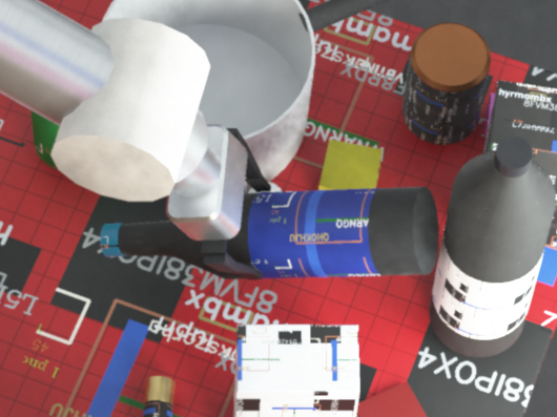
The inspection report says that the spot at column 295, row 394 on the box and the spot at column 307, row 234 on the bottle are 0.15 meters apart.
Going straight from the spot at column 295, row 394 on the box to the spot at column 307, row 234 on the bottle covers 0.15 meters.
